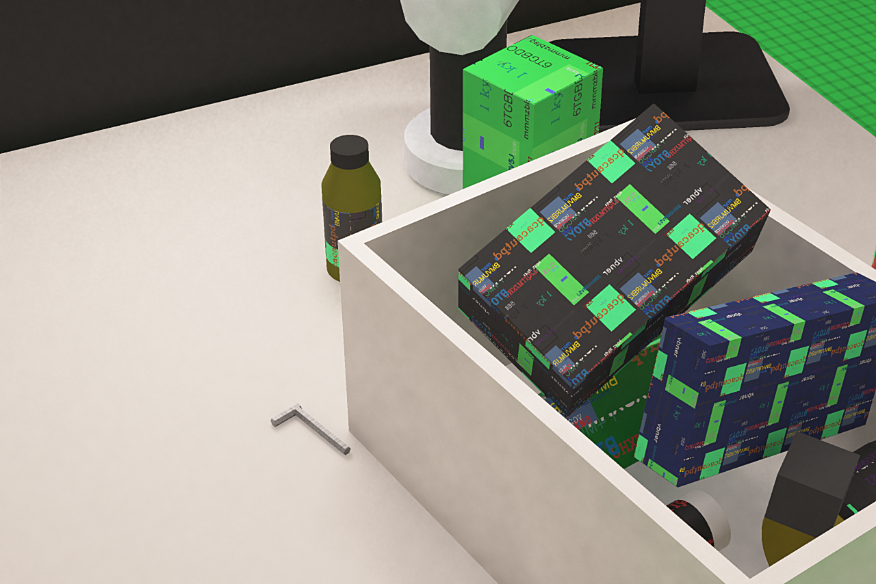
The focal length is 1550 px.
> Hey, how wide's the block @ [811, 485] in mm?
39
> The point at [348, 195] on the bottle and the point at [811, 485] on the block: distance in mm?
463
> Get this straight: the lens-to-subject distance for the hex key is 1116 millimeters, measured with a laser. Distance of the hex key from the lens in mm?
1116
